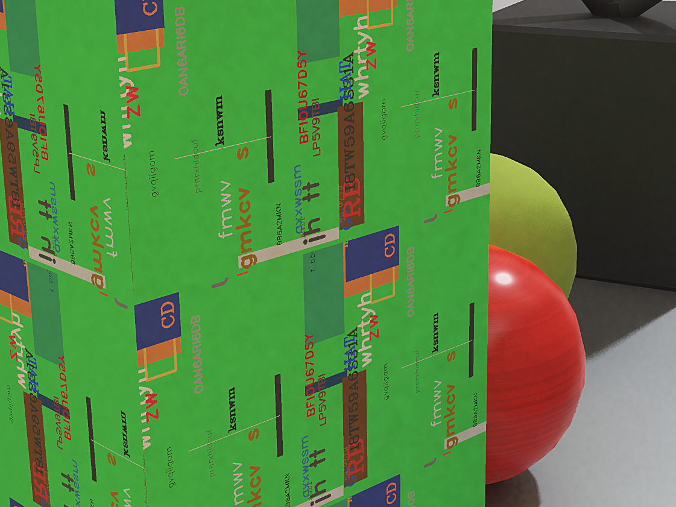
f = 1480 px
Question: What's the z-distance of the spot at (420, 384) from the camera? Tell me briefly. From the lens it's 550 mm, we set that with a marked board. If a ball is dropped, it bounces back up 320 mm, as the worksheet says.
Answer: That's 550 mm.

